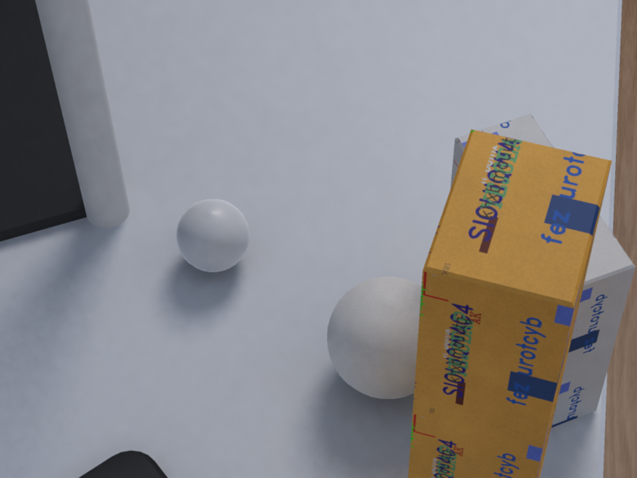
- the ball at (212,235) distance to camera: 51.7 centimetres
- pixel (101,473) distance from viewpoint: 47.7 centimetres
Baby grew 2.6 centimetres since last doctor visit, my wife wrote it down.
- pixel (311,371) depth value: 51 centimetres
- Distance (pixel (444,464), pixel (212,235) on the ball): 15.7 centimetres
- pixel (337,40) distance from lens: 61.3 centimetres
